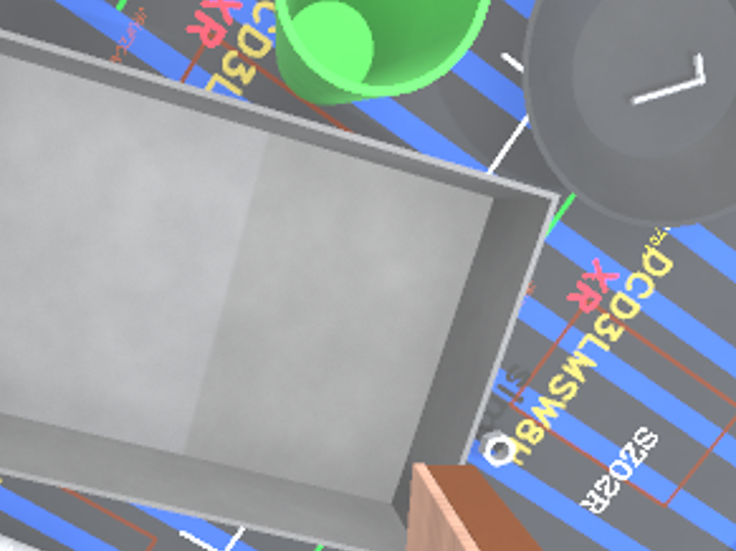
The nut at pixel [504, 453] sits 380 mm from the camera.
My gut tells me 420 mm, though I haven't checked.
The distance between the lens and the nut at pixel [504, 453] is 380 mm.
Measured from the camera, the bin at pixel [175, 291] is 332 mm away.
